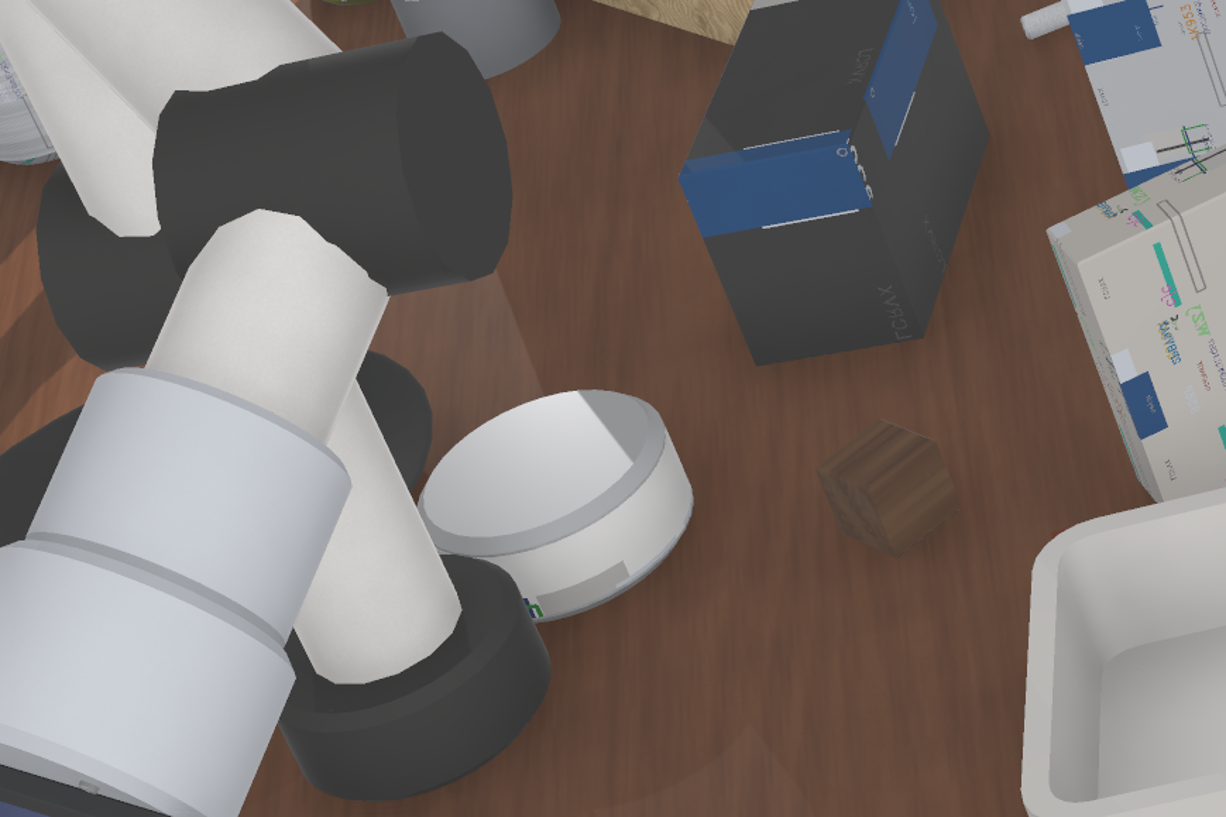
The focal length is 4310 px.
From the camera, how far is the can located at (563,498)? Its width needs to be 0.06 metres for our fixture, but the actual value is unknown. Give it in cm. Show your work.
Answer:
Actual span ≈ 7.7 cm
Endpoints: (455, 554), (675, 450)
Span in the image = √((675 - 455)² + (554 - 450)²) = 243 px
Distance from the camera = focal length × actual span / span in the image = 4310 × 7.7 / 243 = 136.6 cm
